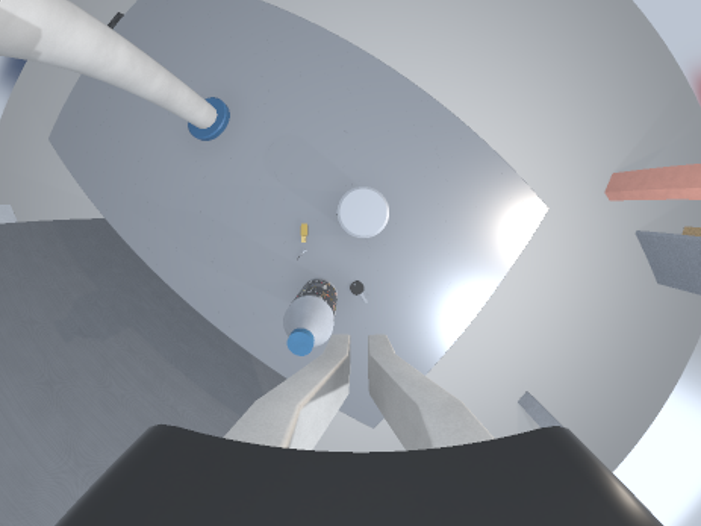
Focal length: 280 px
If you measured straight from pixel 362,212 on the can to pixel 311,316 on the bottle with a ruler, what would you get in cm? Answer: About 15.7 cm
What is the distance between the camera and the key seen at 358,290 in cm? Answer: About 51.1 cm
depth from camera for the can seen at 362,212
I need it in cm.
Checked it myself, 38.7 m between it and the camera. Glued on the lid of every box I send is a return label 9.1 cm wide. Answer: Roughly 38.7 cm. The 38.7 m figure must have the wrong number or unit.
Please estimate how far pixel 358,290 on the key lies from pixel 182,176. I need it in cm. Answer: About 42.3 cm
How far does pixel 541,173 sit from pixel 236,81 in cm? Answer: About 153.5 cm
